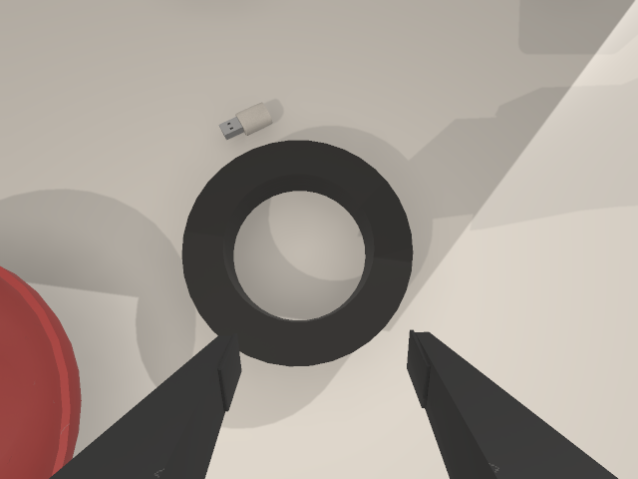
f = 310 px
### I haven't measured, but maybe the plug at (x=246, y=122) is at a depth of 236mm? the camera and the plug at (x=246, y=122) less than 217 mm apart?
yes

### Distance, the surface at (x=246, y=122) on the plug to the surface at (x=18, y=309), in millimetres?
152 mm

